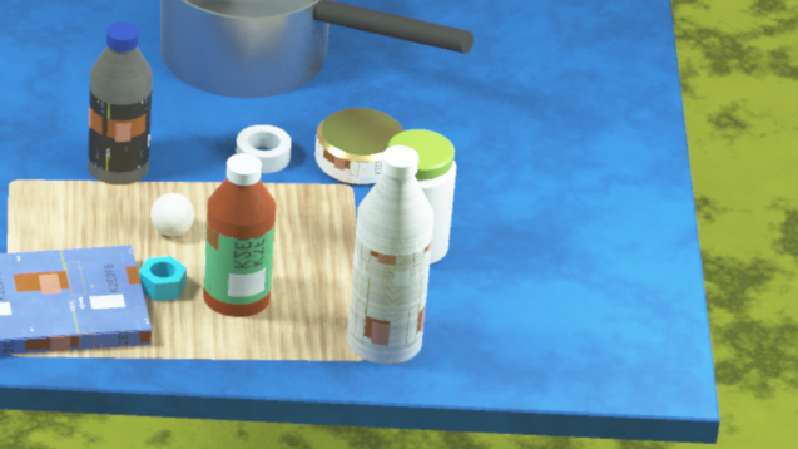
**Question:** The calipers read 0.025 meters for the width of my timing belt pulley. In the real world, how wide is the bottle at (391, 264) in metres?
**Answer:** 0.06 meters

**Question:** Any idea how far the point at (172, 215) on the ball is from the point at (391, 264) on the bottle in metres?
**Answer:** 0.27 meters

